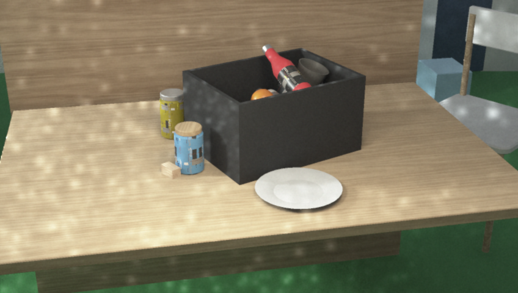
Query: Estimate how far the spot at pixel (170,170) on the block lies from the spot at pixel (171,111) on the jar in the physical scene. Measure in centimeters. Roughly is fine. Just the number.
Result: 25
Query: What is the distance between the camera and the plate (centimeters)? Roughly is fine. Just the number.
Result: 185
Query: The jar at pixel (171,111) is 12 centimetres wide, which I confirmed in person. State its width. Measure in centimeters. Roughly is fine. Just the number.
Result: 12
